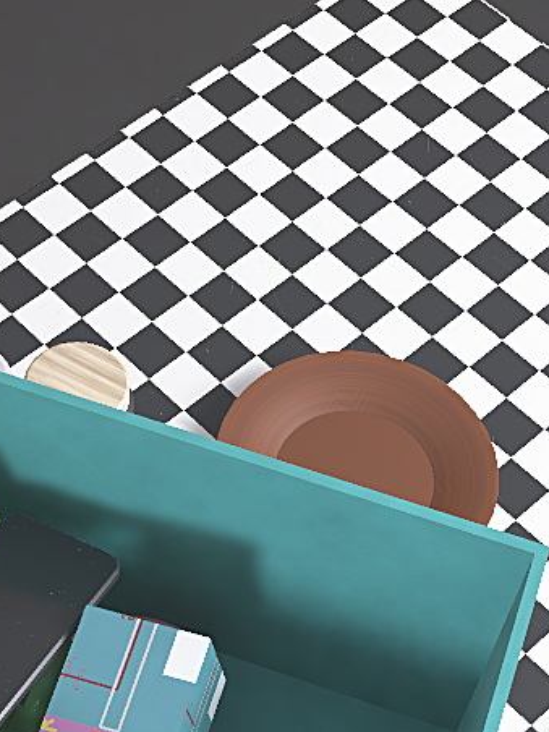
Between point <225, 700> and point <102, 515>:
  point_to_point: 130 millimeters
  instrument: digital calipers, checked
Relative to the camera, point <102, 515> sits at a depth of 837 millimeters.
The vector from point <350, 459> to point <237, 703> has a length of 168 millimeters.
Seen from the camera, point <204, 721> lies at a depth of 772 millimeters.
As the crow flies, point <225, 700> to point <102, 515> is 130 millimeters.
